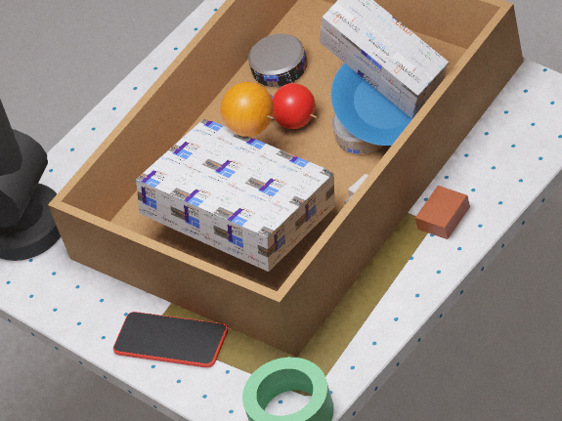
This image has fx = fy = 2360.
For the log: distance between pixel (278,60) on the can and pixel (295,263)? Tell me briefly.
roughly 0.37 m
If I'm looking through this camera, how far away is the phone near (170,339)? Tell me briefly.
Maybe 3.24 m.
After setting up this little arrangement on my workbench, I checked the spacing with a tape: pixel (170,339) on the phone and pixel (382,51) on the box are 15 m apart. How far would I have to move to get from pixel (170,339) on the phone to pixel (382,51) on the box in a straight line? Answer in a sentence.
That 15 m doesn't fit this picture. I'd estimate 0.5 m.
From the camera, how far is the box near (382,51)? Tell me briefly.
Depth: 3.29 m.
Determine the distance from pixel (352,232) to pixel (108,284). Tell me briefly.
Close to 0.37 m.
